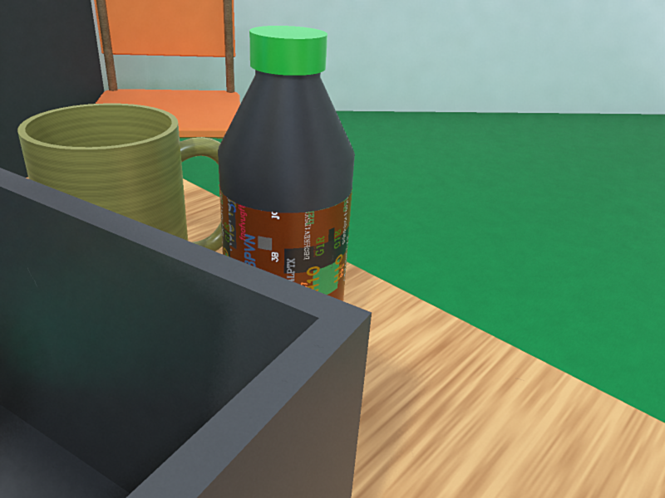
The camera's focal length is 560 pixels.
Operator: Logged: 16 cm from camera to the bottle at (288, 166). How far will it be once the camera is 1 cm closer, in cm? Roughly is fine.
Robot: 15 cm
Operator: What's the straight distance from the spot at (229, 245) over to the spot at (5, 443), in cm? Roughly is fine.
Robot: 9 cm
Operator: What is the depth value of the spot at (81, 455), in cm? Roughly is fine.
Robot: 17 cm
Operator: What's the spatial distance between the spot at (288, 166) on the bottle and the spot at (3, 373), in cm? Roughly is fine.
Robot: 11 cm
